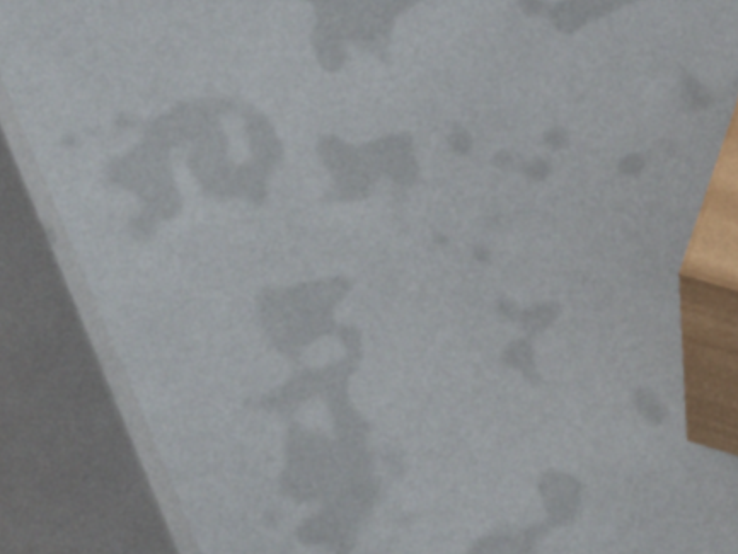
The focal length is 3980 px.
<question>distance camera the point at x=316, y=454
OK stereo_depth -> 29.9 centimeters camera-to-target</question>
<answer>29.9 centimeters</answer>
